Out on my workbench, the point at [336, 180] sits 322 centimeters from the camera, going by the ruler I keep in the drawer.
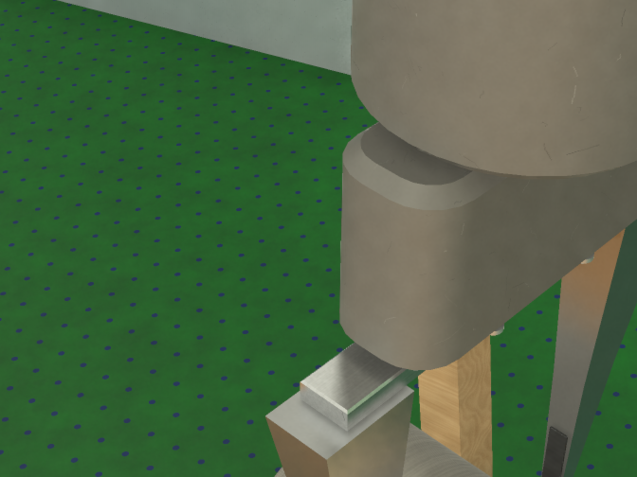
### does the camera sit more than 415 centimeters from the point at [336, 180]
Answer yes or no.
No.

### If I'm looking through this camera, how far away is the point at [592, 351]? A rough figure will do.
It's 47 centimeters away.

